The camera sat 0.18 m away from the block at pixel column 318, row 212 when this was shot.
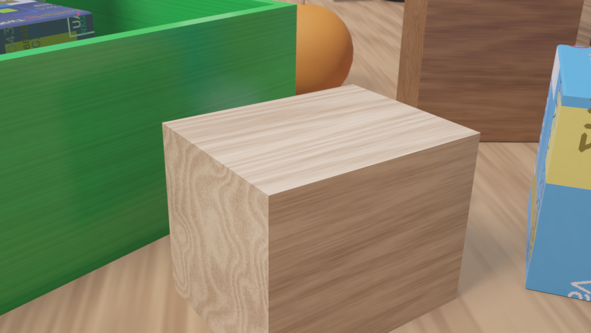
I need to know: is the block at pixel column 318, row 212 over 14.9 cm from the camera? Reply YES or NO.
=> YES.
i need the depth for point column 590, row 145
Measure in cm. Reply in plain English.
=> Along the camera's viewing axis, point column 590, row 145 is 21.7 cm out.
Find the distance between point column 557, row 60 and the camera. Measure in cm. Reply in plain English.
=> Seen from the camera, point column 557, row 60 lies at a depth of 26.6 cm.
